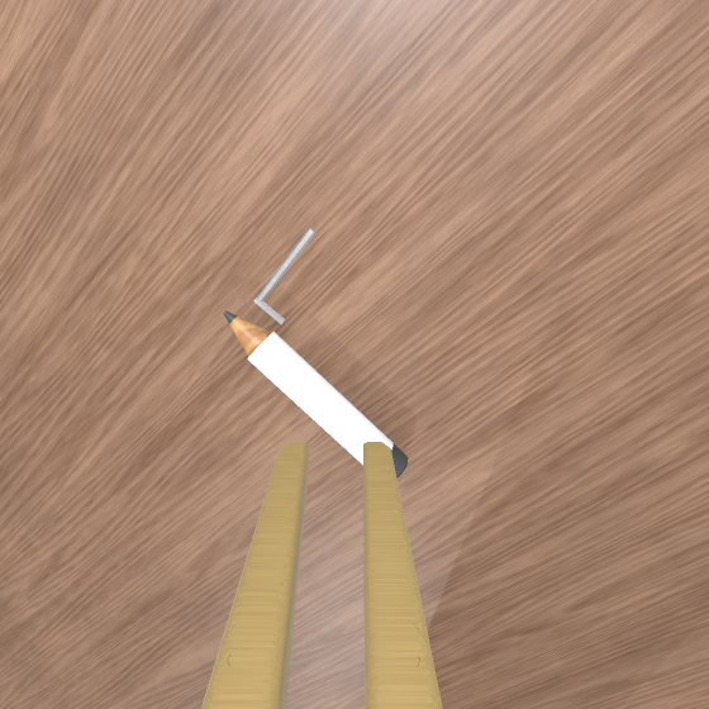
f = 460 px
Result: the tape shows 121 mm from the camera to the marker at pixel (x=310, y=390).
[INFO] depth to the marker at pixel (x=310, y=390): 121 mm
